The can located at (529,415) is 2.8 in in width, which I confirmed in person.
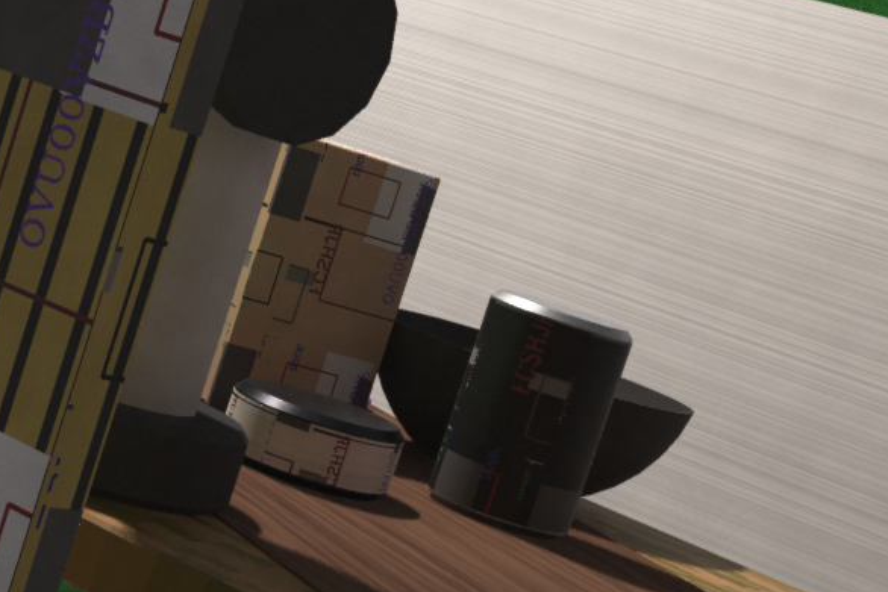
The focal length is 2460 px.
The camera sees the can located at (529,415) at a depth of 46.4 in.
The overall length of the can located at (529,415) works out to 4.3 in.
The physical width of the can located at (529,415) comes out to 2.8 in.
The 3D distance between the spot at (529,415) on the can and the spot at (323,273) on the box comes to 6.6 in.
